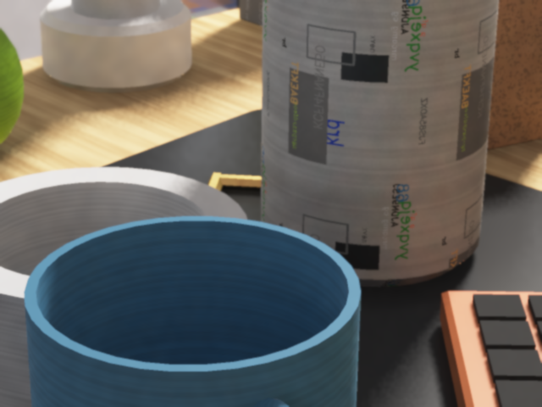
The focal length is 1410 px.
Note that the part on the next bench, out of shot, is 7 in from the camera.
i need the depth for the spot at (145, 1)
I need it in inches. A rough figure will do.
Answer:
28 in
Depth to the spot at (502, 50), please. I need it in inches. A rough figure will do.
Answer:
25 in
